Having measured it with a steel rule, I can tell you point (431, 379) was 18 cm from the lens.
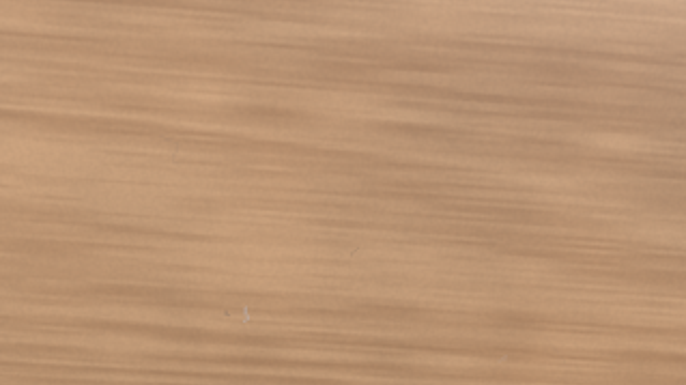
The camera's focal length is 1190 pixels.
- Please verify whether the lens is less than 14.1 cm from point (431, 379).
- no
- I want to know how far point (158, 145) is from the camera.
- approx. 16.7 cm
